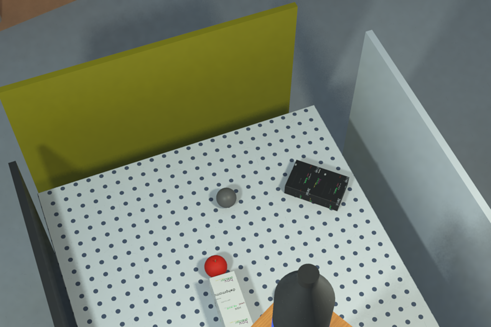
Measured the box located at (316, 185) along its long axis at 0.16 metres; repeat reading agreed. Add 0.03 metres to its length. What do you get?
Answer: 0.19 metres
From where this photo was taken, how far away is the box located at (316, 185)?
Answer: ~2.203 metres
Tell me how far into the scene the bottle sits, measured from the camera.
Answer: ~1.092 metres
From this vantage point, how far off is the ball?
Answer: ~2.165 metres
